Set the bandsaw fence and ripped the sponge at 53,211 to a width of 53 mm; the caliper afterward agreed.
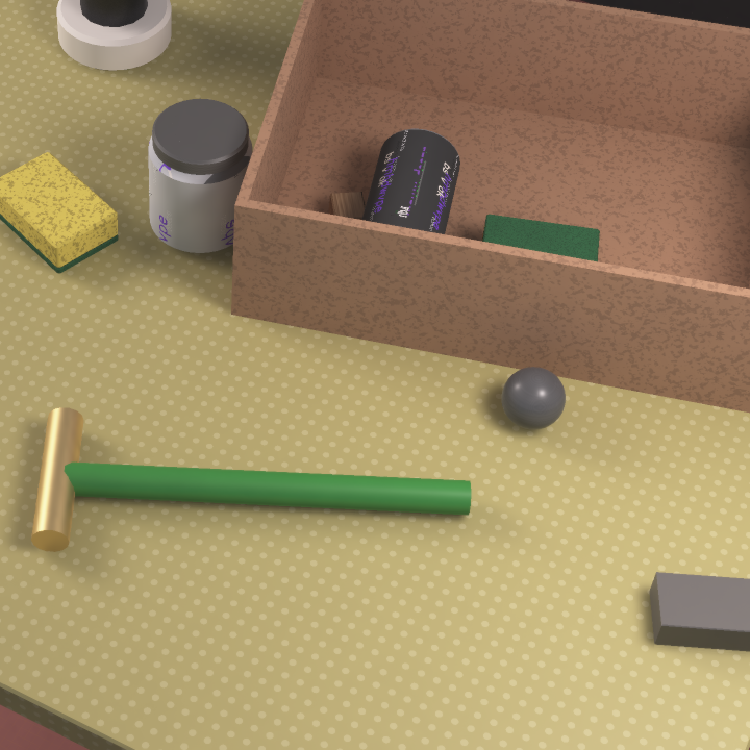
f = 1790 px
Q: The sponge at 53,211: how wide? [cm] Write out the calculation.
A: Real size = 5.3 cm, as given
So the width is 5.3 cm.
